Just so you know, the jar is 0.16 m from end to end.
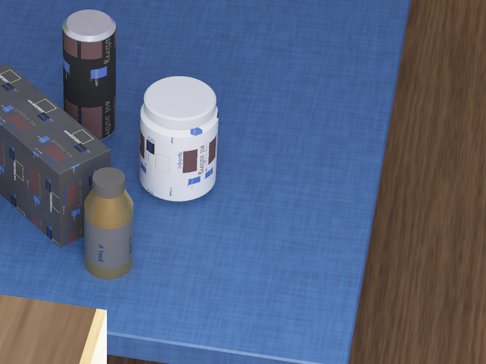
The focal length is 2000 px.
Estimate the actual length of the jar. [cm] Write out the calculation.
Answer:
True size = 16.0 cm (from the question)
No estimate is needed, so the answer is 16.0 cm.
